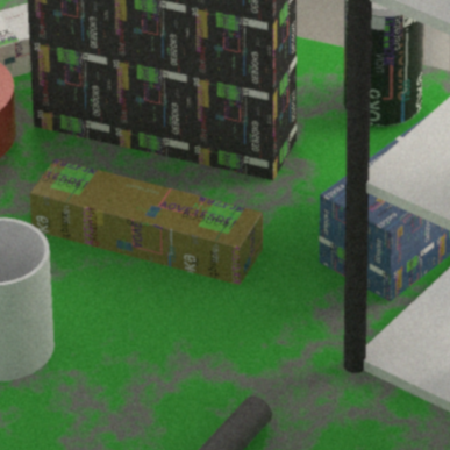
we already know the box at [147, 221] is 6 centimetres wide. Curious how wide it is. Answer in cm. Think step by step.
Actual span = 6.0 cm (your figure)
So the width is 6.0 cm.
